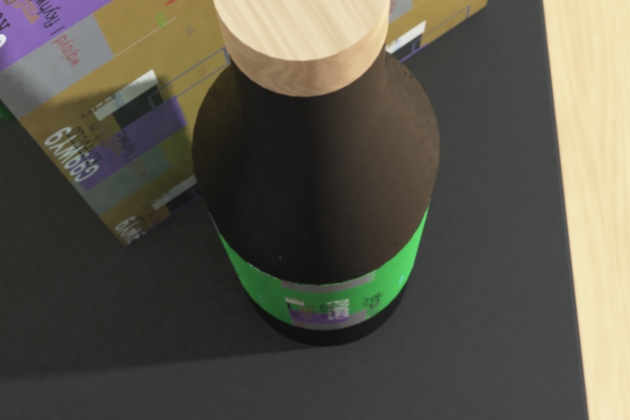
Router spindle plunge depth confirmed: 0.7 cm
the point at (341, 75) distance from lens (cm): 20.1
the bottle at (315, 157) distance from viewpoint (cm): 24
